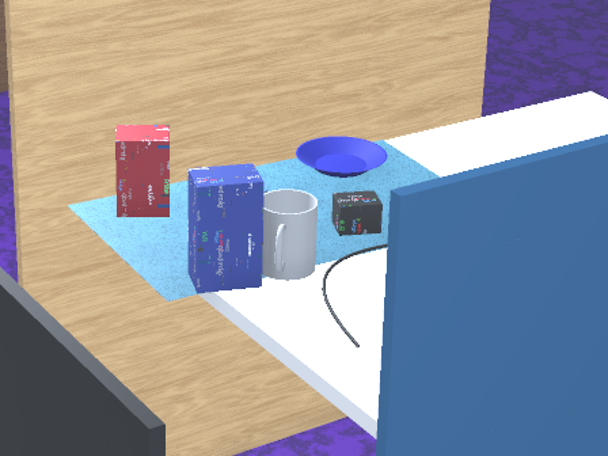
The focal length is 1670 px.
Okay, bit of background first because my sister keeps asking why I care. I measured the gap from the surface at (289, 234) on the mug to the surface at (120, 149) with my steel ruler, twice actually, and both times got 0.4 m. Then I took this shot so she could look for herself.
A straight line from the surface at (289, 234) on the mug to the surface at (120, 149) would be 0.4 m long.
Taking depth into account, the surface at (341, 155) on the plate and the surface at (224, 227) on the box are 0.6 m apart.
